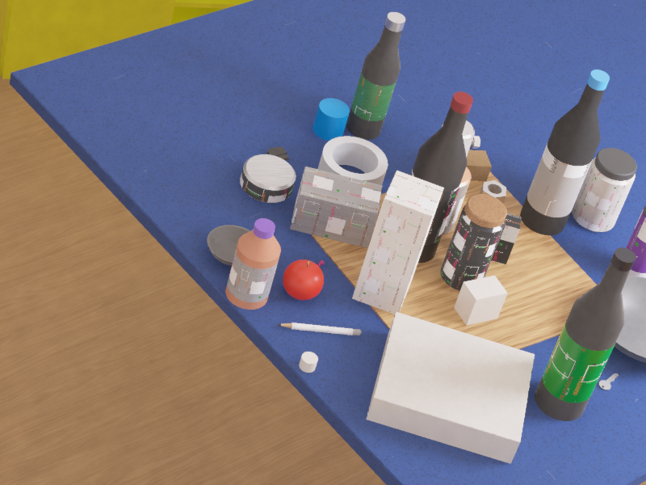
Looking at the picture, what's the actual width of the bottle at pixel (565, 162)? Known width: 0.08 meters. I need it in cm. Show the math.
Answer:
Physical span ≈ 8.0 cm (given)
There's nothing to calculate: the width is 8.0 cm.
